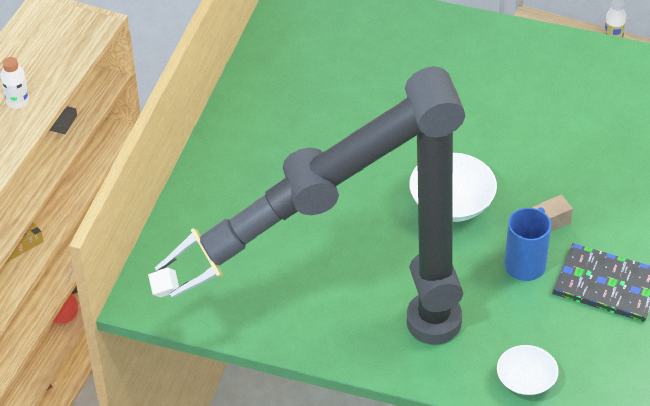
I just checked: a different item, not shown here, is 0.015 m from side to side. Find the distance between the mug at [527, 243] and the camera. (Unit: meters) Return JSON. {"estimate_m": 3.13}
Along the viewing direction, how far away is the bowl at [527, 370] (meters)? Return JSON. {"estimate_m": 3.07}
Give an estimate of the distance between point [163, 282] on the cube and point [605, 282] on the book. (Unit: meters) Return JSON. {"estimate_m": 0.83}
